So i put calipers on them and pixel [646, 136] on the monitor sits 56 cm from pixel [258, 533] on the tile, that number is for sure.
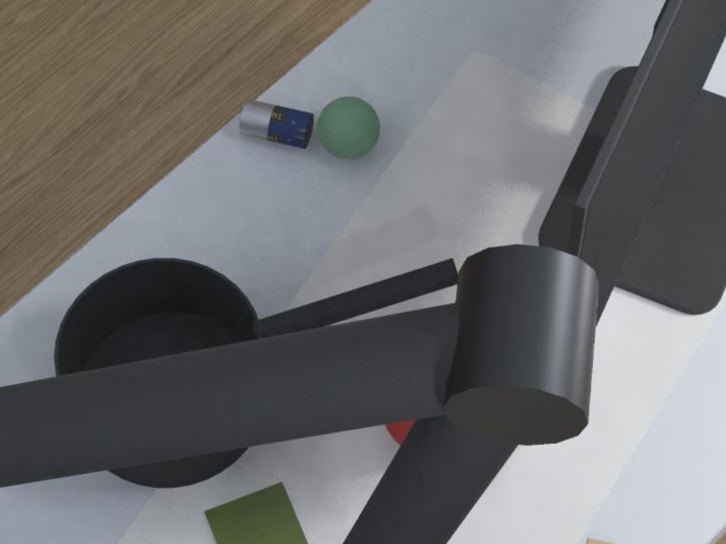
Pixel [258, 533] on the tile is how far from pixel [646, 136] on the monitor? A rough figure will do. 56 cm
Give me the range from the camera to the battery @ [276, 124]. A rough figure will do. 224 cm
